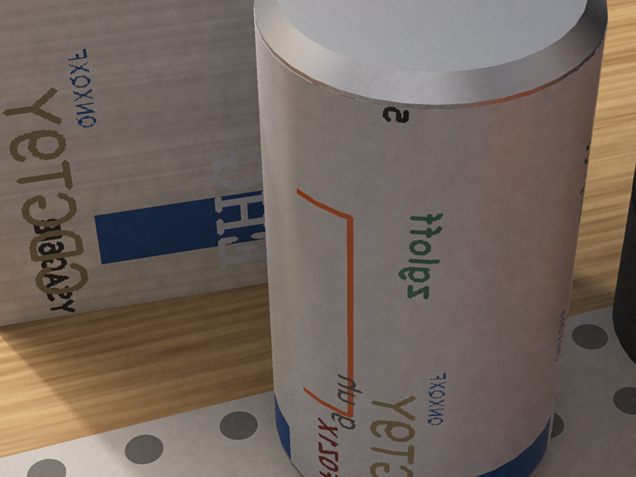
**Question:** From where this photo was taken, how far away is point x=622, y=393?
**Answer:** 35.3cm

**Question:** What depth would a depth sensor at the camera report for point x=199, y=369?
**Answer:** 36.3cm

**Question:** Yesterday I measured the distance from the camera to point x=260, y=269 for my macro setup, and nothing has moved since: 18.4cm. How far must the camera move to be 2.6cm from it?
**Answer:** 15.8cm

